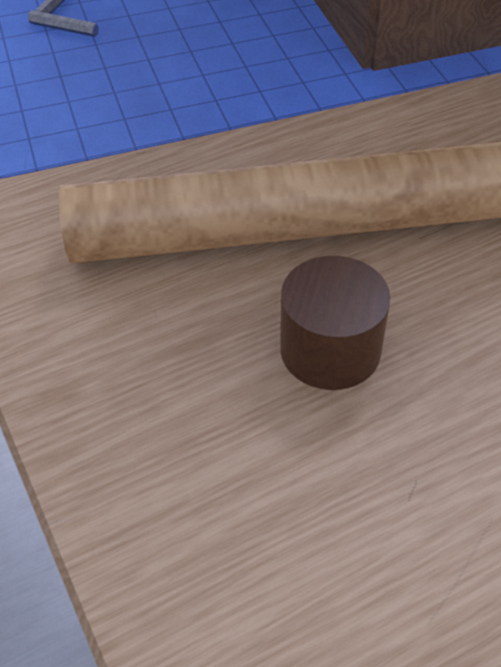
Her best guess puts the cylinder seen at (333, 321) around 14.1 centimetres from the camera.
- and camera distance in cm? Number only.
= 22.3
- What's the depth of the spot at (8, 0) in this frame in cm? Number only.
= 37.8
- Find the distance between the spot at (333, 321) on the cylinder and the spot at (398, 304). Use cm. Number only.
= 4.4
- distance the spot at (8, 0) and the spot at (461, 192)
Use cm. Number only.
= 23.8
